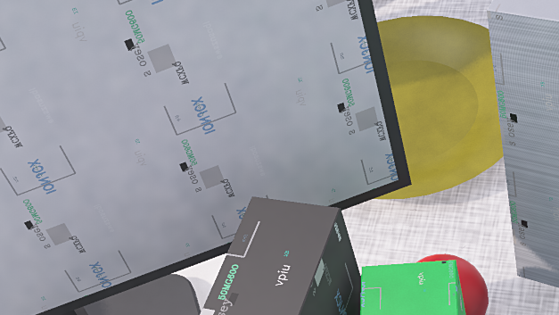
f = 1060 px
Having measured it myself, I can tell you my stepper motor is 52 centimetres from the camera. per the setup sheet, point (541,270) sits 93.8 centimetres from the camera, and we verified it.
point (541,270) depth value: 93.8 centimetres.
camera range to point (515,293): 95.2 centimetres.
